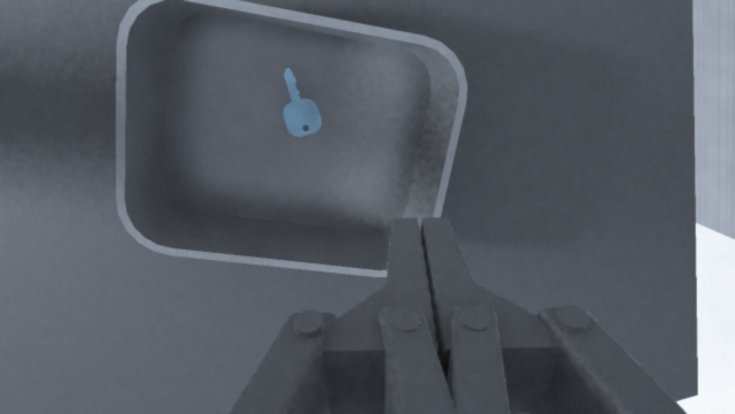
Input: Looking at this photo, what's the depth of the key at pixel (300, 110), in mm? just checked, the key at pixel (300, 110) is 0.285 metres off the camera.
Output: 285 millimeters
